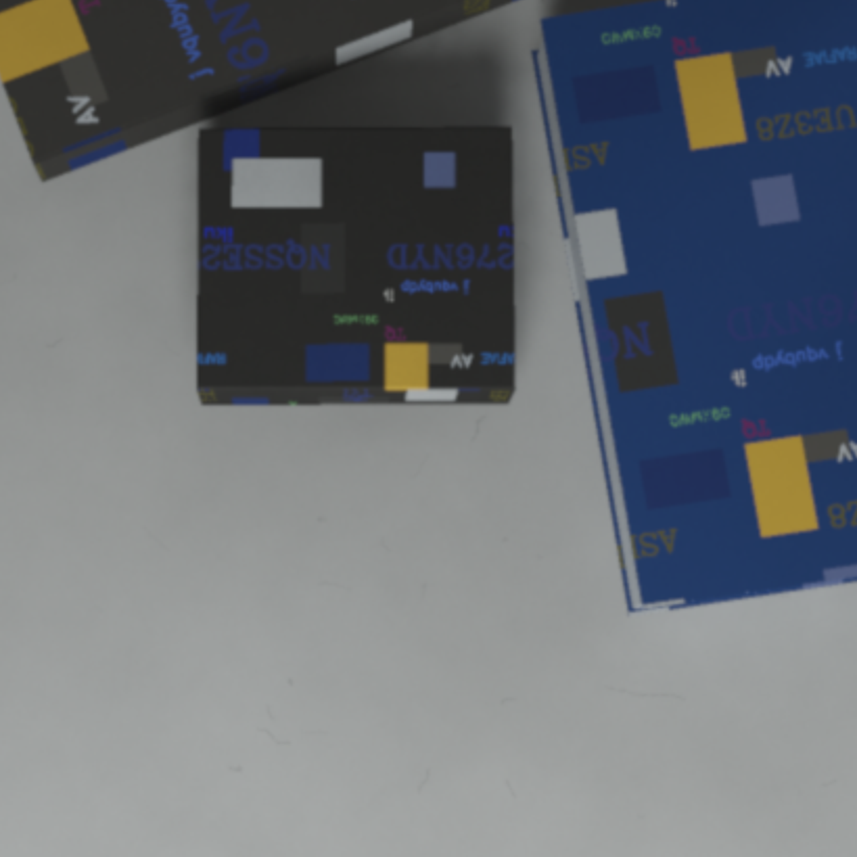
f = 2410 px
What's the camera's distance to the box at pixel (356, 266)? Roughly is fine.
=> approx. 68cm
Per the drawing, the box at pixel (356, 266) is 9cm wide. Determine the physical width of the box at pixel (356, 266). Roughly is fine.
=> 9cm
